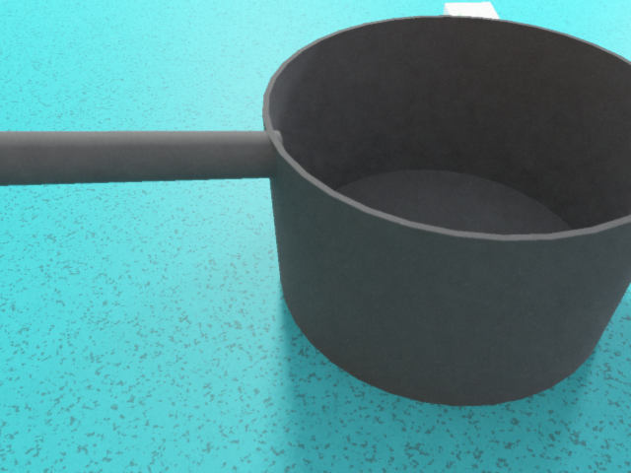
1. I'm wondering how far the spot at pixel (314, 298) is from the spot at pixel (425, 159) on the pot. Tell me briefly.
Somewhere around 177 mm.
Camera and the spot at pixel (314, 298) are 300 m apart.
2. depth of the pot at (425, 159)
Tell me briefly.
Roughly 431 mm from the viewpoint.
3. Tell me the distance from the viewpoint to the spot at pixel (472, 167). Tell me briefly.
Around 427 mm.
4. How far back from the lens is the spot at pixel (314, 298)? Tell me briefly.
That 300 m doesn't fit this picture. I'd estimate 297 mm.
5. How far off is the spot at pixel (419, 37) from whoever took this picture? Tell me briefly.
The depth is 372 mm.
